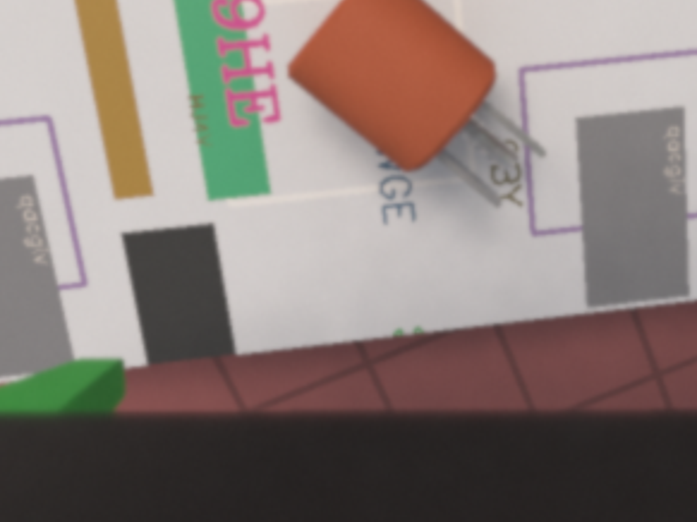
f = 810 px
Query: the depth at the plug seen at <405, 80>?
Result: around 0.135 m
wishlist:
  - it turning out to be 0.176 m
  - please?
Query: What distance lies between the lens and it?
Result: around 0.135 m
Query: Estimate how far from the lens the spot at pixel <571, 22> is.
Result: around 0.161 m
